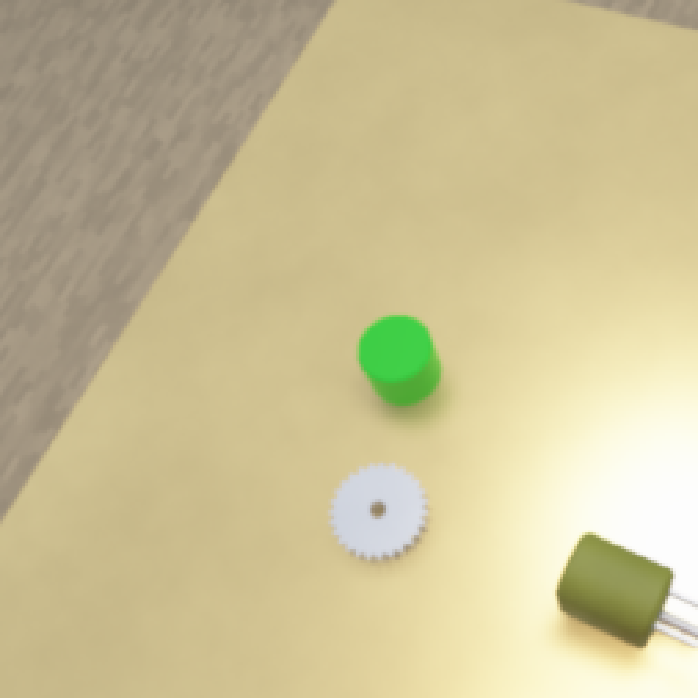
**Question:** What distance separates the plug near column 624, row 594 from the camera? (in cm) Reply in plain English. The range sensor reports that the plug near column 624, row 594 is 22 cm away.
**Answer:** It's 22 cm away.

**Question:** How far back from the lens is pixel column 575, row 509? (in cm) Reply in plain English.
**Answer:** The depth is 27 cm.

